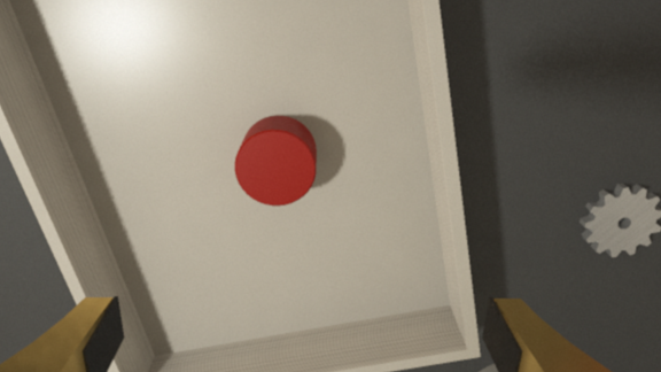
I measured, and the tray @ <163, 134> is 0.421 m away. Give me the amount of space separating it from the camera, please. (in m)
The stated value is 0.421 m.
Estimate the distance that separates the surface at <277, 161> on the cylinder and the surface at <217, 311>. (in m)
0.185 m
